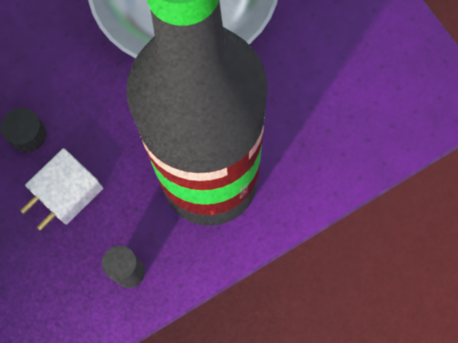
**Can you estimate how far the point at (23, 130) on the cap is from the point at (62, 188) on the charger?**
approx. 60 mm

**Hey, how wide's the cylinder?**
approx. 23 mm

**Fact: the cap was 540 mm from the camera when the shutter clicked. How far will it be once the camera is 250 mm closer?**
290 mm

